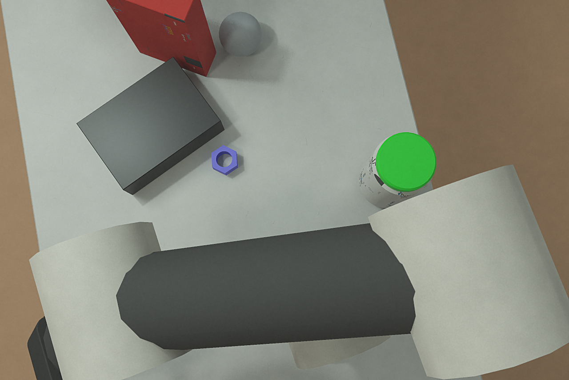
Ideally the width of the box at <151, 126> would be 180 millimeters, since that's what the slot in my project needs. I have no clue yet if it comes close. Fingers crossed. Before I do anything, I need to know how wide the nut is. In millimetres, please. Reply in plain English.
Somewhere near 36 millimeters.
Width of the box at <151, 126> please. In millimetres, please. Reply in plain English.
It measures about 147 millimeters.
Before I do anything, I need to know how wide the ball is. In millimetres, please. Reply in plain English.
Looks like 56 millimeters.
